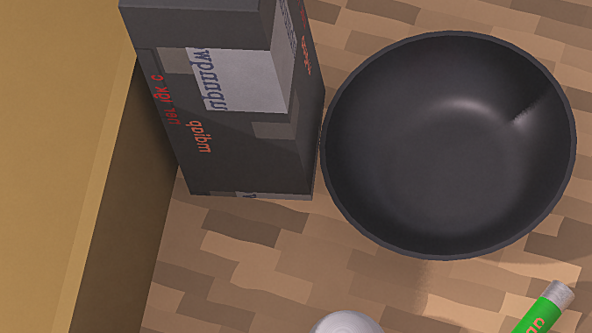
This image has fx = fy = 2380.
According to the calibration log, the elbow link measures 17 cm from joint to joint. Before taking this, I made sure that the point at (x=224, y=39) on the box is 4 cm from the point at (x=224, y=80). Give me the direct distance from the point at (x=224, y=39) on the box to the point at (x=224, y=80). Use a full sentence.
The point at (x=224, y=39) on the box and the point at (x=224, y=80) are 4 cm apart.

